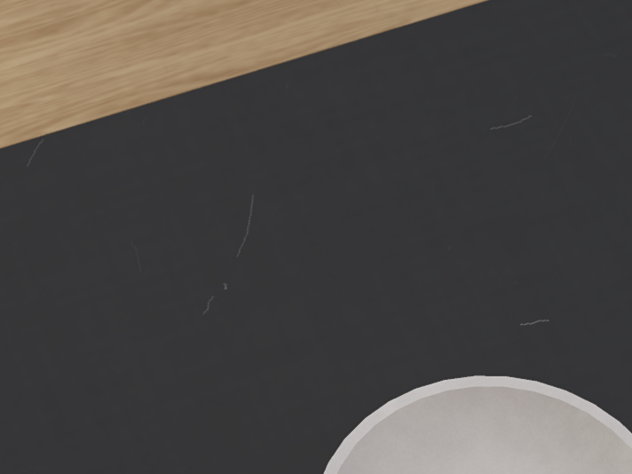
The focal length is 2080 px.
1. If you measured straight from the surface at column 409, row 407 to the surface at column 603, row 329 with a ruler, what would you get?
2.7 inches
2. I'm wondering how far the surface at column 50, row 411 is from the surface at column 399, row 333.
3.6 inches
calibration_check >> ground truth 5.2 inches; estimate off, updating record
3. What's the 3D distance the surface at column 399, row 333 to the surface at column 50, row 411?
5.2 inches
